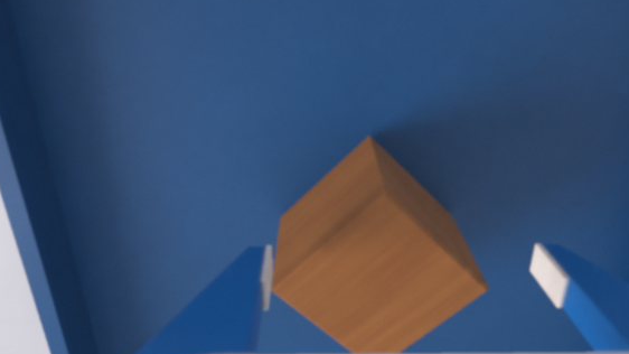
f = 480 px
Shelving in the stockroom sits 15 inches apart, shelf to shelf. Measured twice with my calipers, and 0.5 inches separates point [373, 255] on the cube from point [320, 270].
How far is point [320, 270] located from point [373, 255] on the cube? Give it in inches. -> 0.5 inches.
